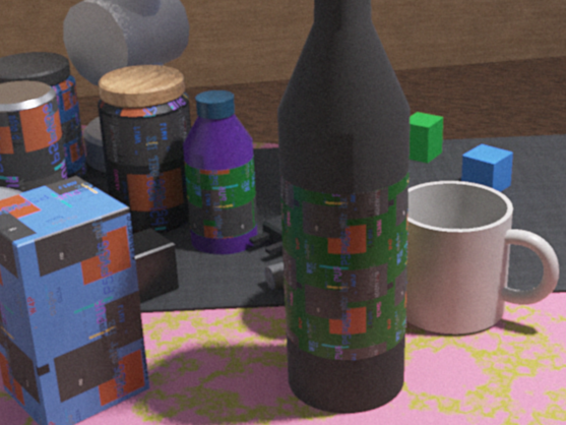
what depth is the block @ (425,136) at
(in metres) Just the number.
0.933
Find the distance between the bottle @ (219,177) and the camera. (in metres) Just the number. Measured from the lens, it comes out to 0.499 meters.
0.499
